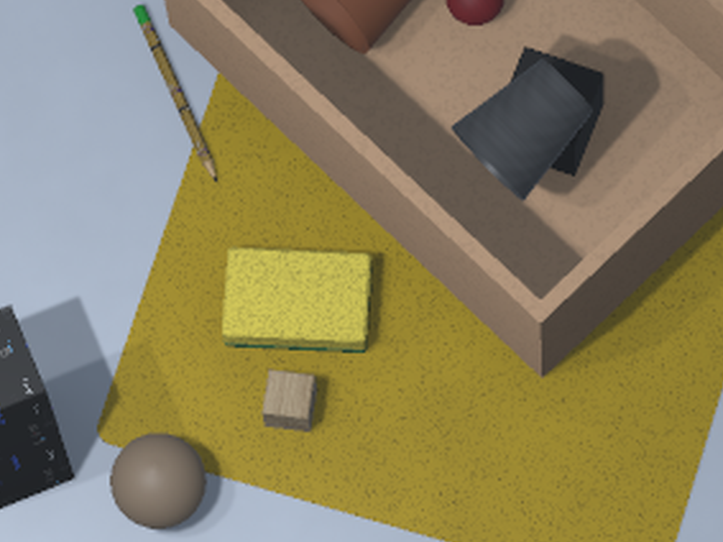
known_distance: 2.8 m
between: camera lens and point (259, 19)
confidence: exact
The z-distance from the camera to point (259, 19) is 2.8 m.
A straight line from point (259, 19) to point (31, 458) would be 0.29 m long.
